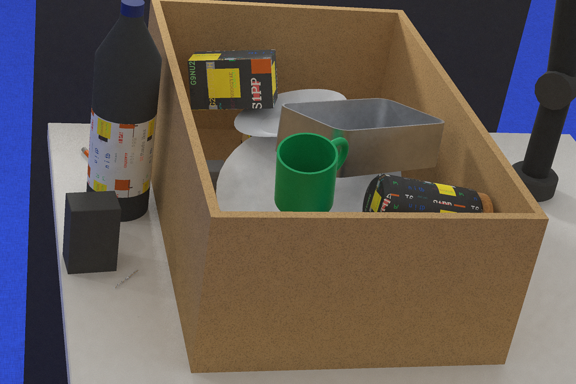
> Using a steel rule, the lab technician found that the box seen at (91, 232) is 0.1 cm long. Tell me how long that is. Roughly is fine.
It looks closer to 0.1 m, so I'd double-check that 0.1 cm.
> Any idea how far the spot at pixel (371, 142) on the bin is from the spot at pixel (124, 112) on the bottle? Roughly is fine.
0.3 m
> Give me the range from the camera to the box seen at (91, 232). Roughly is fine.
1.5 m
